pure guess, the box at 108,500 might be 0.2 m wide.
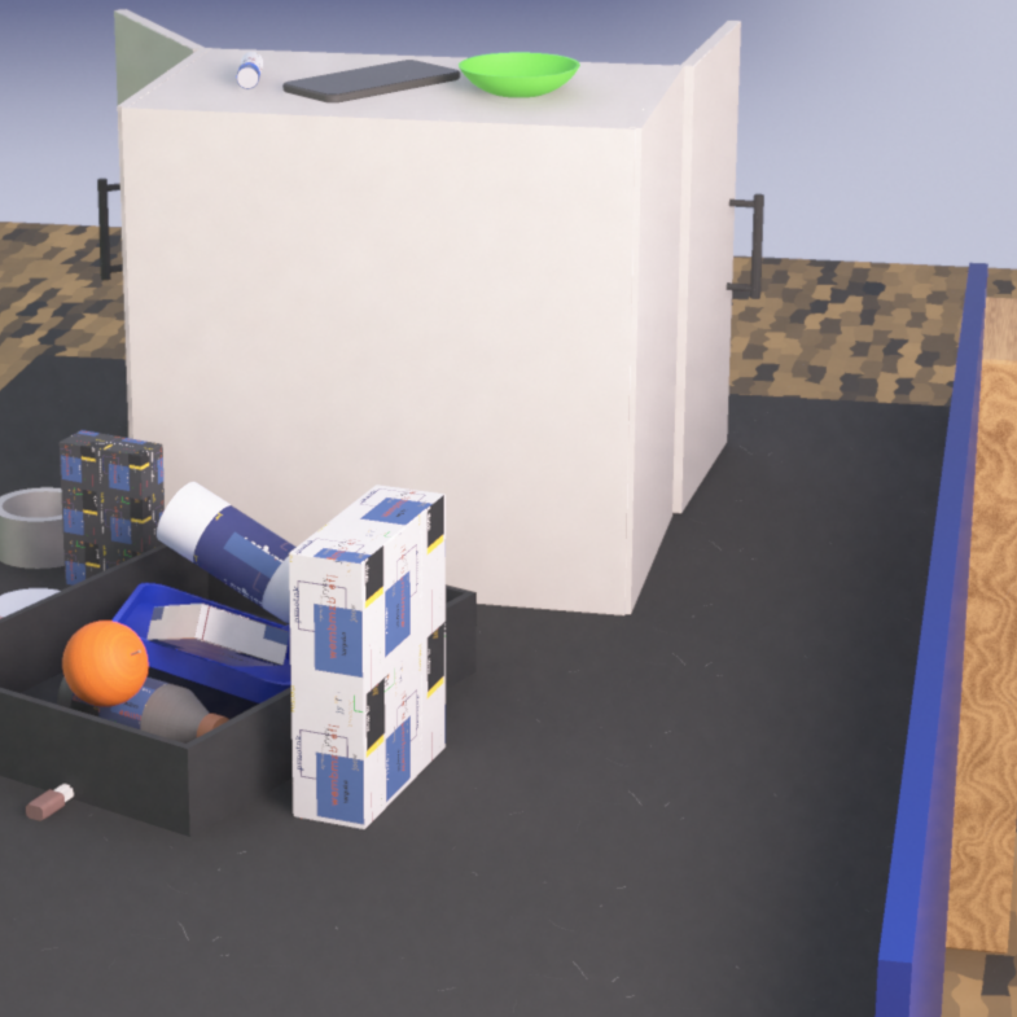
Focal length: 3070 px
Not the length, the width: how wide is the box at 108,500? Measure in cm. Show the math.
Distance: about 279.2 cm
Opposite edges: (63, 509), (164, 505)
Span in the image = sqrt((164 - 63)^2 + (509 - 505)^2) = 101 px
True span = distance * span in the image / focal length = 279.2 * 101 / 3070 = 9.2 cm
